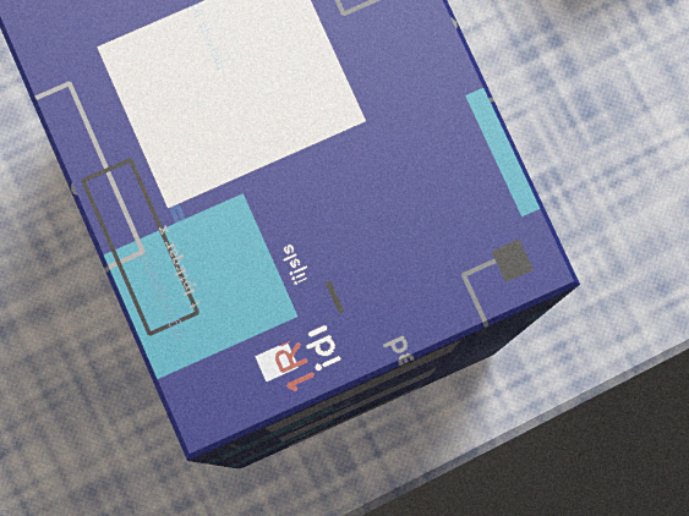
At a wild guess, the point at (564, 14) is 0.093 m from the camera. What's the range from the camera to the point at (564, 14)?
0.448 m
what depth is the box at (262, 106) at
0.285 m
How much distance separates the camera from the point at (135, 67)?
0.285 m
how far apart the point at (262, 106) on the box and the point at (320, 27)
0.015 m
